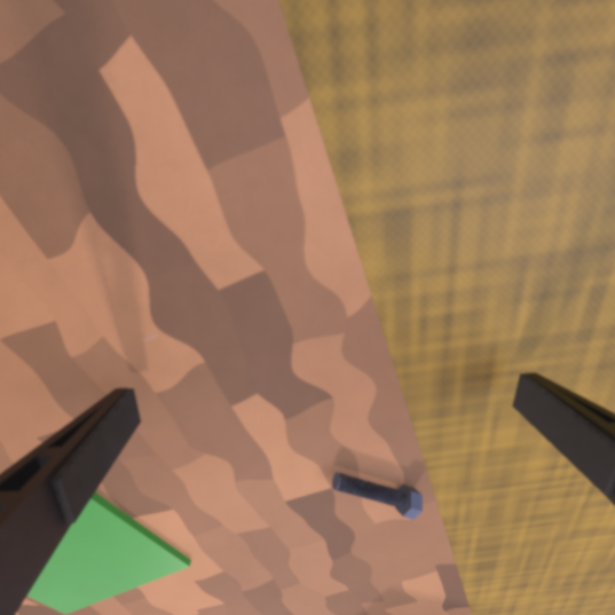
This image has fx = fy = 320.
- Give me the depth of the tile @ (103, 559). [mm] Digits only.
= 133
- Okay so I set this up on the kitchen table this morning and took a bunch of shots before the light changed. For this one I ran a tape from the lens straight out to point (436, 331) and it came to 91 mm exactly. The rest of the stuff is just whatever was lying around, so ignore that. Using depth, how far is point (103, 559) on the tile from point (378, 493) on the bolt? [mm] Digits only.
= 112
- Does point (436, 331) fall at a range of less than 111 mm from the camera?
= Yes
